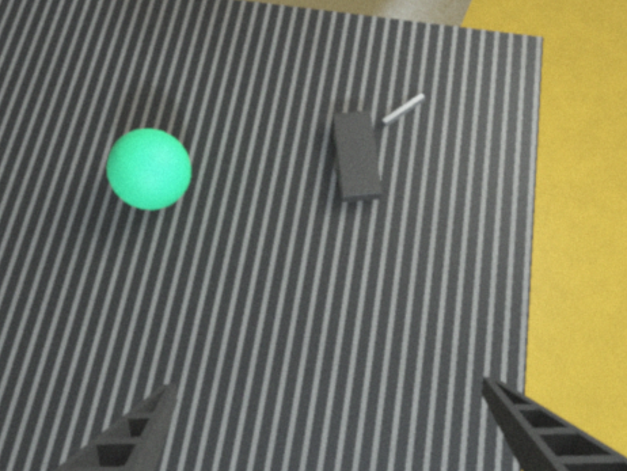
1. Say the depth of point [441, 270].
15.7 inches
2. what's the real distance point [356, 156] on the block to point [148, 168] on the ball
6.8 inches
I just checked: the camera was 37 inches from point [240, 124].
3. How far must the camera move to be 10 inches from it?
27 inches
